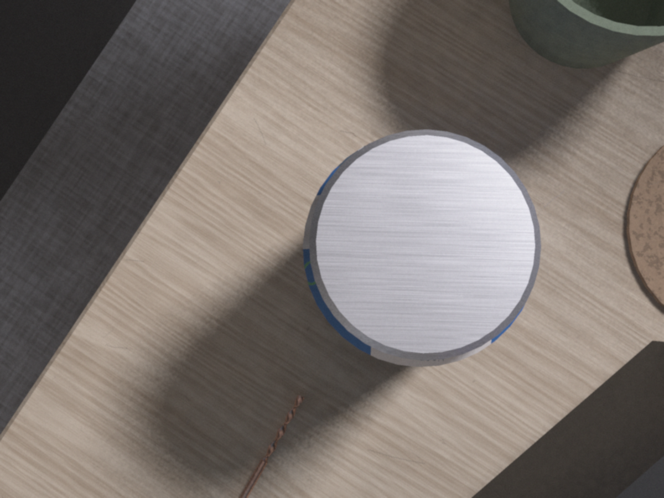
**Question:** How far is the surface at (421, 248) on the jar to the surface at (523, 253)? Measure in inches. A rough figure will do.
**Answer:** 1

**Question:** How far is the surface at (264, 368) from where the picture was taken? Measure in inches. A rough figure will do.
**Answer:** 15

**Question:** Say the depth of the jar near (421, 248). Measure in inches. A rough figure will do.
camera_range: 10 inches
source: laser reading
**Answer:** 10

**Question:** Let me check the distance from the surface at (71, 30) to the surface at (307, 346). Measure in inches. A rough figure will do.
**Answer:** 31

